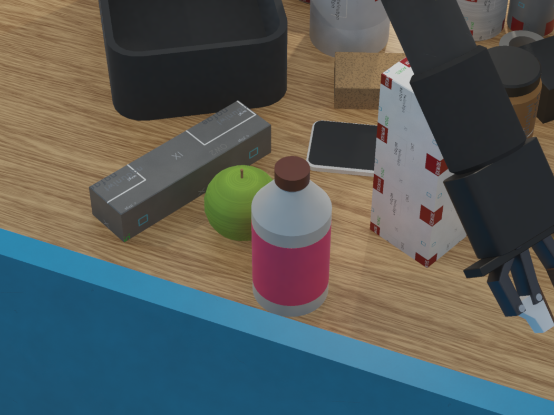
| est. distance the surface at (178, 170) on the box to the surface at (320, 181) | 14.4 centimetres. |
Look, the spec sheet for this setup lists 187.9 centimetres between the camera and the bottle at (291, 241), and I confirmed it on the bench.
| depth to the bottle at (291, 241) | 187.9 centimetres. |
